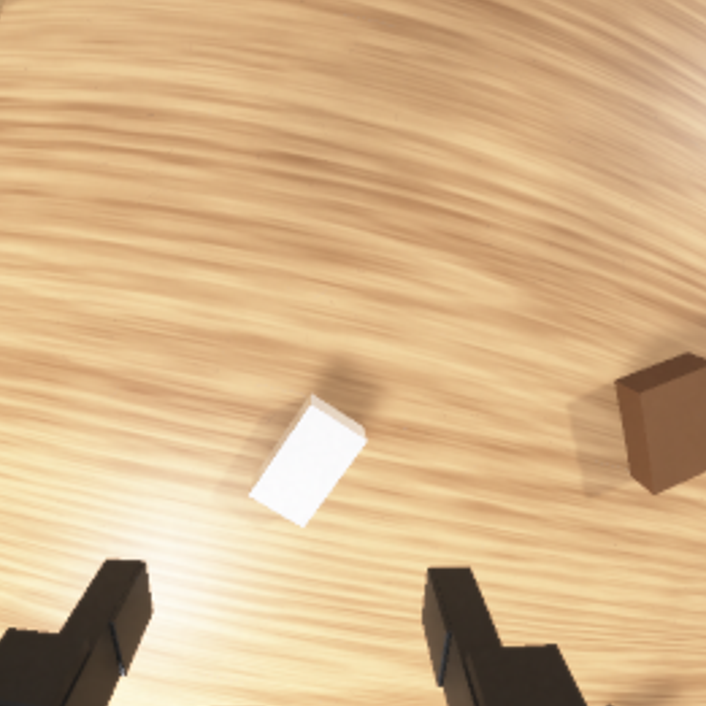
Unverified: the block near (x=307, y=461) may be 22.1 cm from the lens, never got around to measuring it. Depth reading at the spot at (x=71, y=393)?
24.7 cm.

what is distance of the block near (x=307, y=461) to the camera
Around 24 cm.

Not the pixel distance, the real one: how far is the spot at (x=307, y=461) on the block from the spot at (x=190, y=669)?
I'd say 15.2 cm.

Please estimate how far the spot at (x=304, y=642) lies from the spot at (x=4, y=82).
Roughly 32.2 cm in a straight line.

